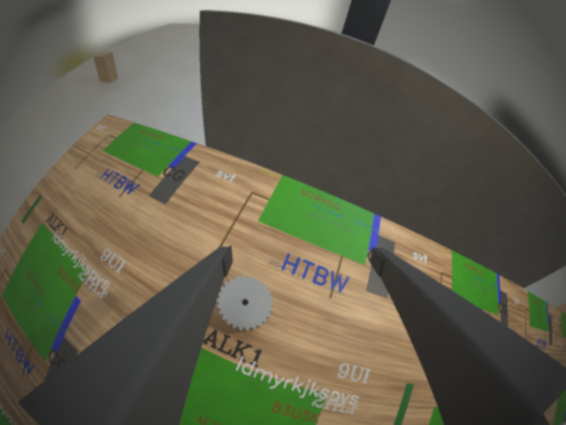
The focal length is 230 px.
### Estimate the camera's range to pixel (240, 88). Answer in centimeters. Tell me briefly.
58.3 centimetres.

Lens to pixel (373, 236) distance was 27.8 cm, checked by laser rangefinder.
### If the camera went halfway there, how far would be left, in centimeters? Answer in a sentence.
It works out to 13.9 centimetres.

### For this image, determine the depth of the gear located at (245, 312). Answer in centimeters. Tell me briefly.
18.6 centimetres from the camera.

